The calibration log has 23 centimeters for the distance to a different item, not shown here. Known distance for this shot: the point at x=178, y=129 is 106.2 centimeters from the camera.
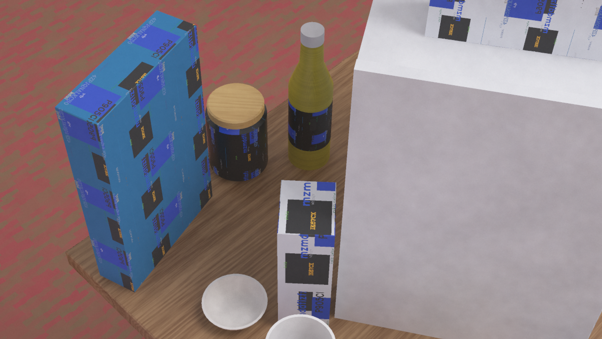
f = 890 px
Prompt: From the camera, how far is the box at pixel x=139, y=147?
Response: 99.4 centimeters

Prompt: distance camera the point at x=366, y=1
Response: 299.4 centimeters

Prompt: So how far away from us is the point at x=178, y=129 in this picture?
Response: 106.2 centimeters

